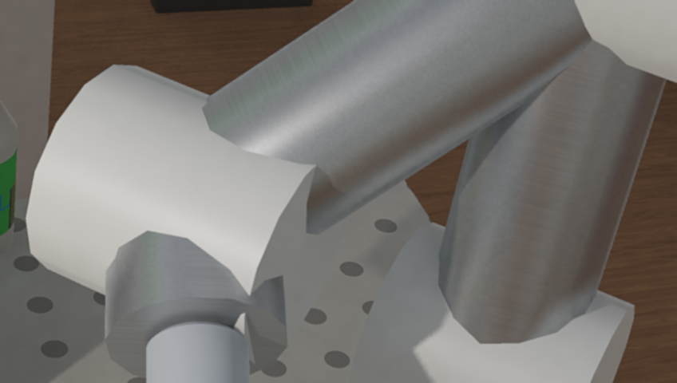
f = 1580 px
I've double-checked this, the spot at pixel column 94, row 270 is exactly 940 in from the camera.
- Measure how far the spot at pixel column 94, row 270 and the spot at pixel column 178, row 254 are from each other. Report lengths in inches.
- 2.2 in
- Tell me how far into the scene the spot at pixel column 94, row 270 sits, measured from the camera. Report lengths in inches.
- It looks closer to 28.1 in, so I'd double-check that 940 in.
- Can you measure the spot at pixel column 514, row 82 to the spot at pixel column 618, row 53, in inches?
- 1.8 in
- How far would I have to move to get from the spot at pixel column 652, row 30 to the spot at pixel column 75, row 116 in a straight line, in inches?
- 10.1 in
